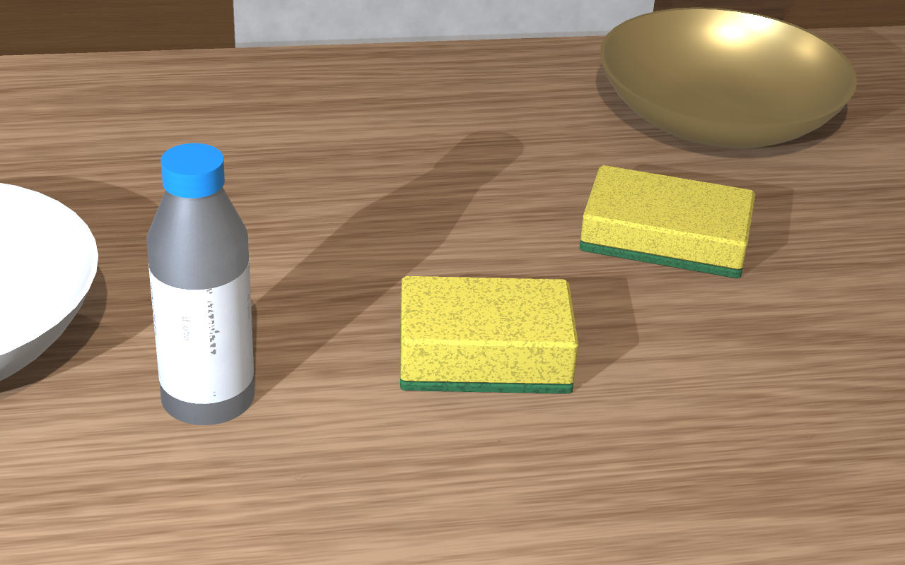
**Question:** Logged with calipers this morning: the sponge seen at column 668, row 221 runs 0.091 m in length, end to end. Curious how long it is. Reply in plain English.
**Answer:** The true length of the sponge seen at column 668, row 221, not its pixel size, is 0.091 m.

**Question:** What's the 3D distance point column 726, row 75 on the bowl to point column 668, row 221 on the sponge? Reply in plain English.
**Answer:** The straight-line distance between point column 726, row 75 on the bowl and point column 668, row 221 on the sponge is 0.225 m.

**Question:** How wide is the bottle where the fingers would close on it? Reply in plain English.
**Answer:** Measured across, the bottle comes to 0.045 m.

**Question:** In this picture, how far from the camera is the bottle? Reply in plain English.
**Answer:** The camera sees the bottle at a depth of 0.658 m.

